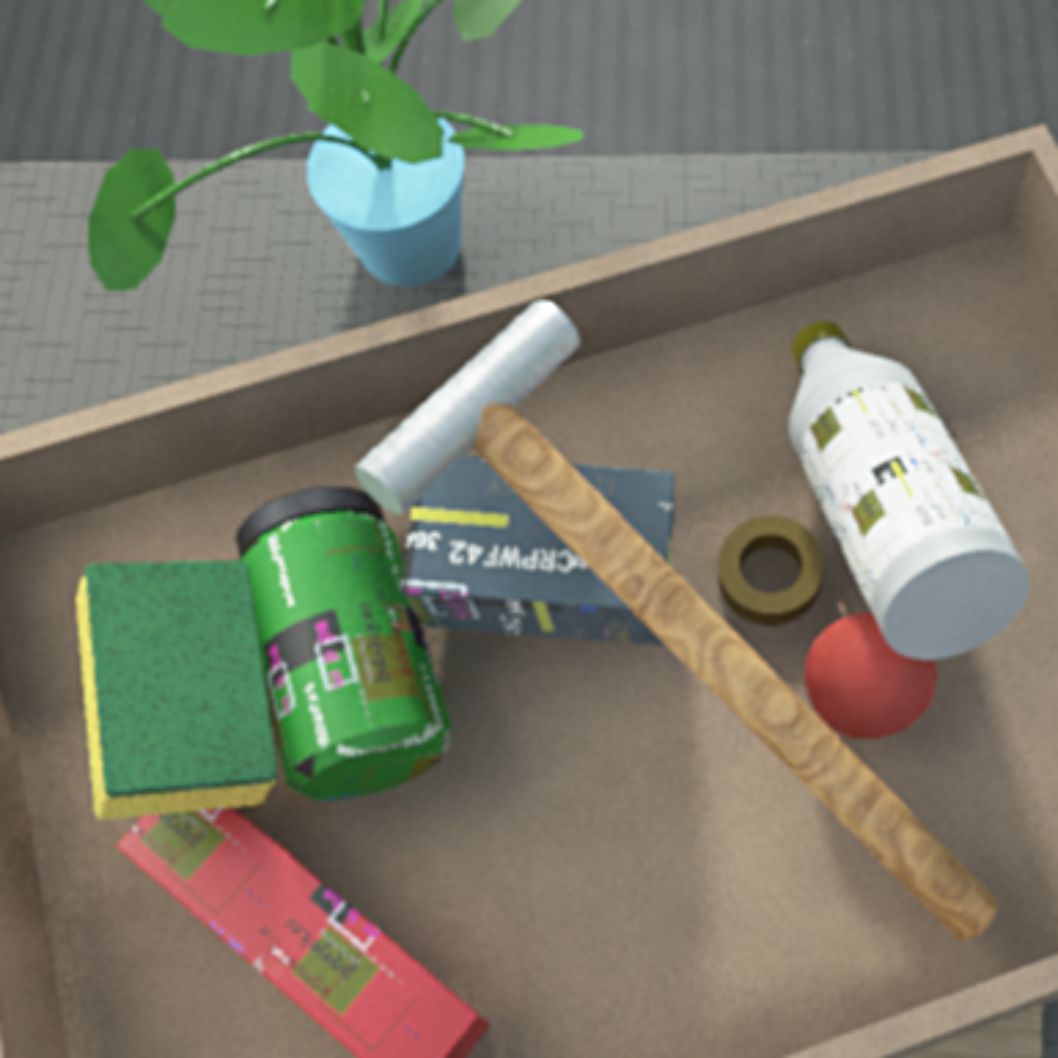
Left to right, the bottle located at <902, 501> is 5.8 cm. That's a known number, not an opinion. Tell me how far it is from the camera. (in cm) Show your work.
Physical size = 5.8 cm (from the question)
Edges: (828, 517), (958, 452)
Size in the image = √((958 - 828)² + (517 - 452)²) = 145 px
Focal length ≈ 1550 px
Depth = focal length · physical size / size in the image = 1550 · 5.8 / 145 = 62.0 cm
